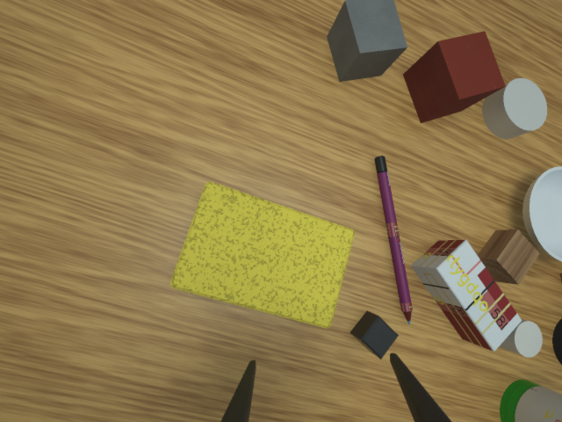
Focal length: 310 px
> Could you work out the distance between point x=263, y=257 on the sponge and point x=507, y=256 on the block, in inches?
8.5
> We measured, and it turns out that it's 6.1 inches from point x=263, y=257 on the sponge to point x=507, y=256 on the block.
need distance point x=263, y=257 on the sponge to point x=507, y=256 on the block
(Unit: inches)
6.1
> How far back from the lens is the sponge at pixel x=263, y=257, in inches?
6.1
